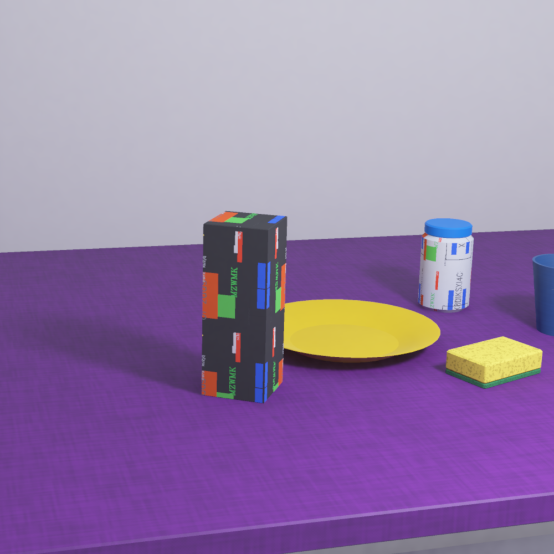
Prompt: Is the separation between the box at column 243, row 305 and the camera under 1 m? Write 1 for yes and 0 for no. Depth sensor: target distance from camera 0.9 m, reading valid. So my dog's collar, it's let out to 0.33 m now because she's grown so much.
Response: 1

